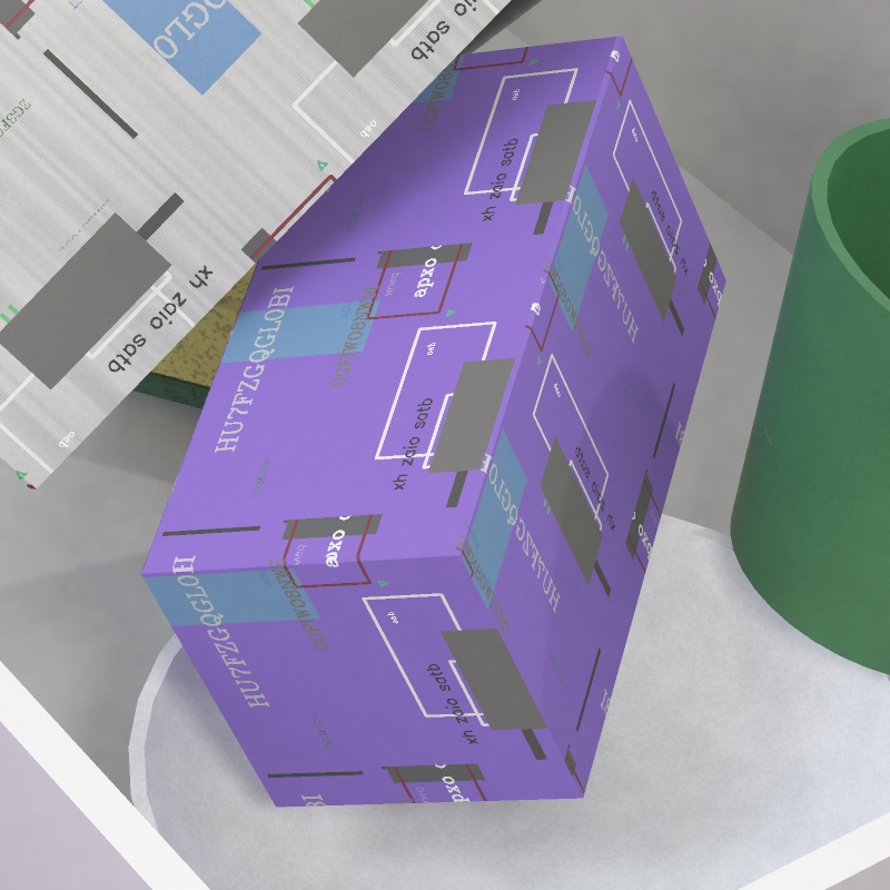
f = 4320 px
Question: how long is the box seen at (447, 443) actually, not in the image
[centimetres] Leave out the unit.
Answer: 15.4

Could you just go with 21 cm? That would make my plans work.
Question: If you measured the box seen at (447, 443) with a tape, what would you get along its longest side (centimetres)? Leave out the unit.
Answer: 15.4

